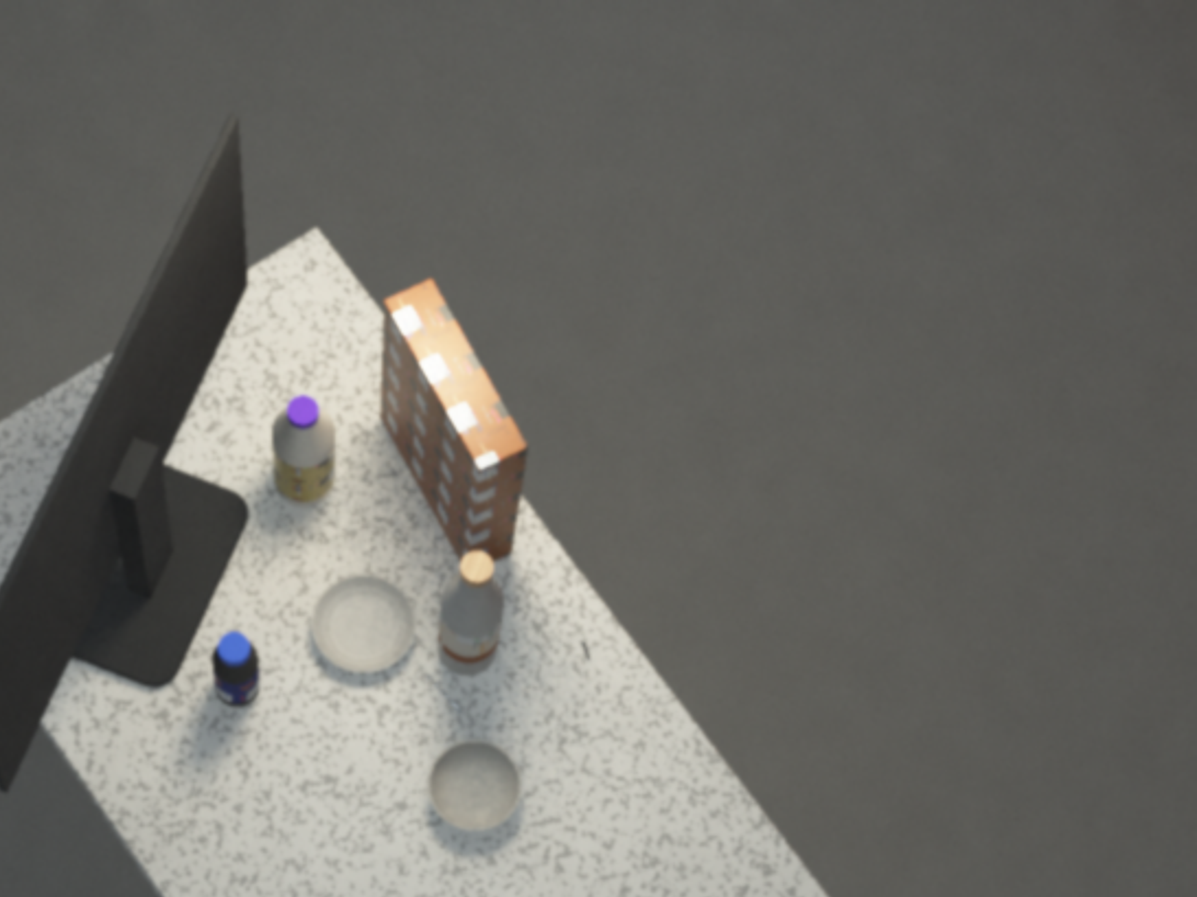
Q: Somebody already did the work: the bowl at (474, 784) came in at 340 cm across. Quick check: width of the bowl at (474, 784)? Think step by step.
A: 340 cm can't be right, so I'll go by the picture.
Depth ≈ 304.9 cm
Edges: (428, 785), (520, 785)
Size in pixels = 520 − 428 = 92 px
Focal length ≈ 3150 px
Real size = depth × size in pixels / focal length = 304.9 × 92 / 3150 = 8.9 cm
